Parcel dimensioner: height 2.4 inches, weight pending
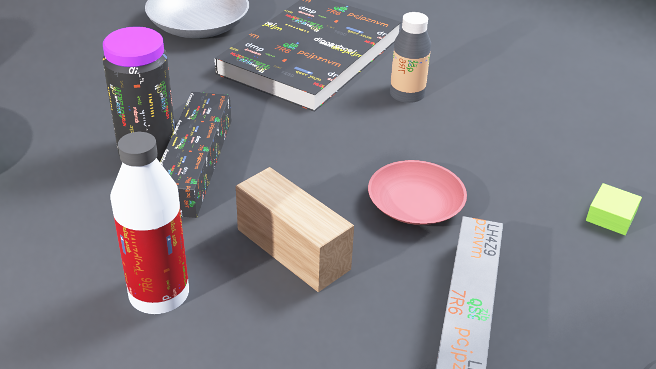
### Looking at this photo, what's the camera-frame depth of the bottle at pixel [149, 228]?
about 26.6 inches

